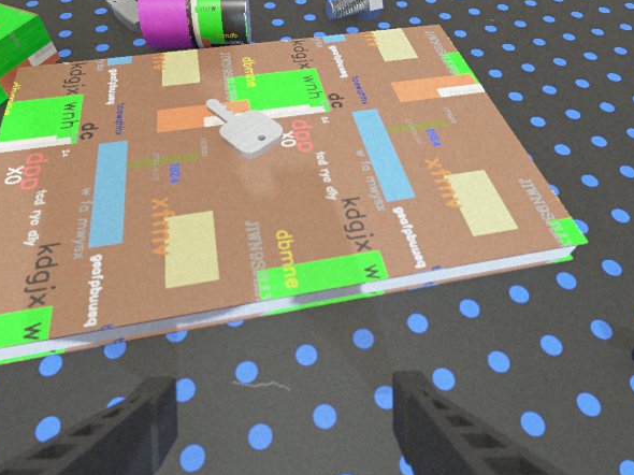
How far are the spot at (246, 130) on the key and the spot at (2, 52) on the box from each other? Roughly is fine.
about 0.14m

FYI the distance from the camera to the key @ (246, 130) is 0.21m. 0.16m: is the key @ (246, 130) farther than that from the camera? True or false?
true

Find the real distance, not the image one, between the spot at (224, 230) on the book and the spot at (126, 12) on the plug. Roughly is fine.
about 0.2m

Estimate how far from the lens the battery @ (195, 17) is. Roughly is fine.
about 0.25m

